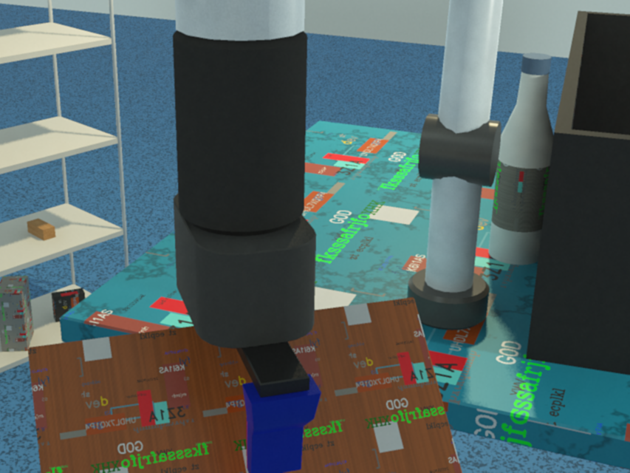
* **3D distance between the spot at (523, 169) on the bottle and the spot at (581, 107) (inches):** 15.1
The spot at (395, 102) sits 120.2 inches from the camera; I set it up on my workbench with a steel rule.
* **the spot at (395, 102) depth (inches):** 120.2
